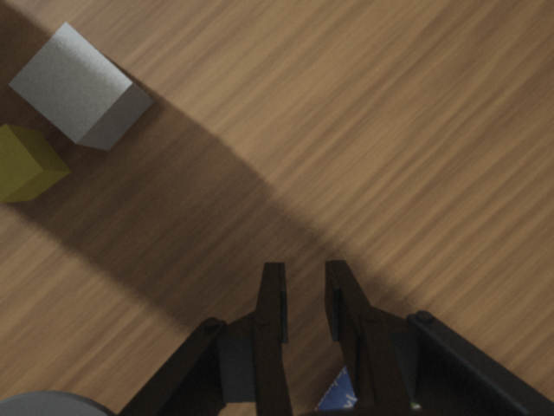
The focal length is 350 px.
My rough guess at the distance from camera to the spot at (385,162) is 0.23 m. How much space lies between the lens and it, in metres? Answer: 0.186 m
